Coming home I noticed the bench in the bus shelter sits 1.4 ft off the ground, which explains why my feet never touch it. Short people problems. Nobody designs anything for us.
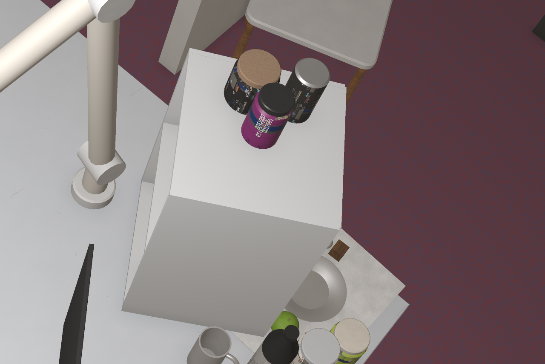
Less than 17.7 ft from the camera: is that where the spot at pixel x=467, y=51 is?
yes

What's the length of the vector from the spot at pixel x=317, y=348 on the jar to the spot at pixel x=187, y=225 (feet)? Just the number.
1.5

